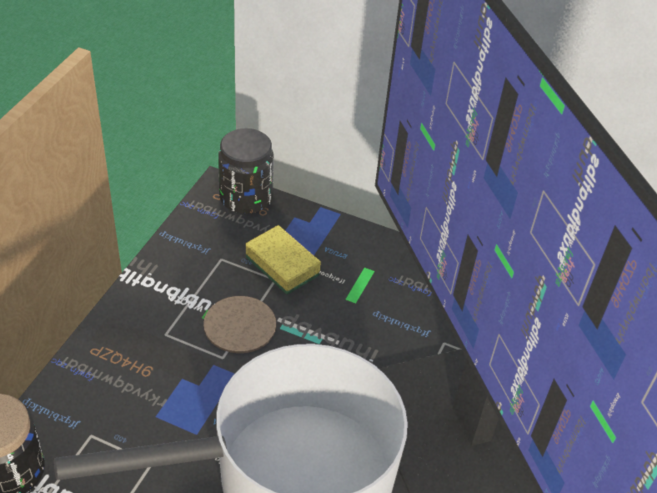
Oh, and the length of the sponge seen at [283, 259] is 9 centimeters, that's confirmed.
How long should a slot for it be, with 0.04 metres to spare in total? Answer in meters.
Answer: 0.13 metres
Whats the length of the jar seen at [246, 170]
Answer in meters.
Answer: around 0.11 metres
